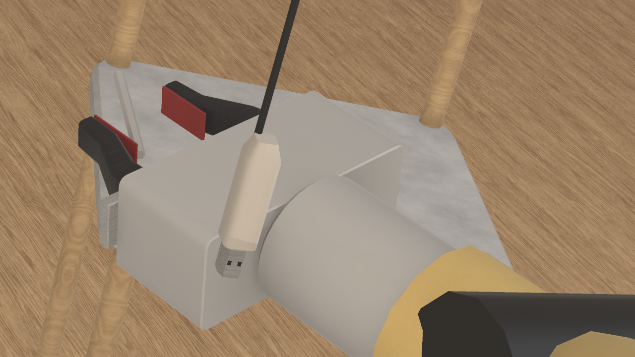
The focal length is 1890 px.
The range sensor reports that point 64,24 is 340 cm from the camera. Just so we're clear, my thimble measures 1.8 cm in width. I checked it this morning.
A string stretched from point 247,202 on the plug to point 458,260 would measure 15.1 cm.
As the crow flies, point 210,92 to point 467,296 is 146.9 cm.
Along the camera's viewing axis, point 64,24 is 340 cm out.
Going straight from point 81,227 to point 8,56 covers 105.1 cm.
